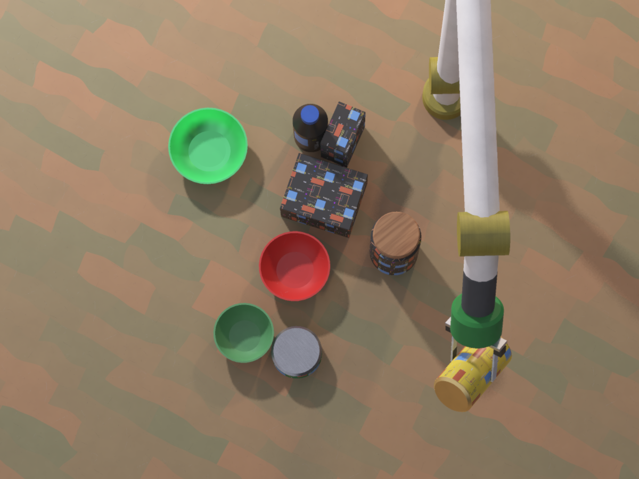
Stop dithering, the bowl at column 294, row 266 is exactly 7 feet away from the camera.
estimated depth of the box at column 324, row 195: 6.9 feet
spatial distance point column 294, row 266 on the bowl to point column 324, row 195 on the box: 0.3 feet
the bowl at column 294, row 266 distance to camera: 7 feet
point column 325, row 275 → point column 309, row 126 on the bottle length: 0.6 feet
